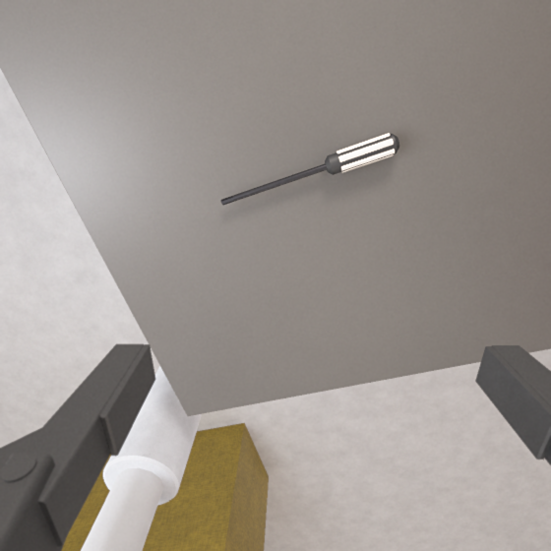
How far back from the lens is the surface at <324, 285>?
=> I'd estimate 11.7 inches.
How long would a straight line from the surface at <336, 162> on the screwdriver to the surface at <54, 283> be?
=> Estimated: 50.4 inches.
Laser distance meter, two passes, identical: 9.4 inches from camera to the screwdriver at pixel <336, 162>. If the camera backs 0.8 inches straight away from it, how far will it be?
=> It works out to 10.2 inches.
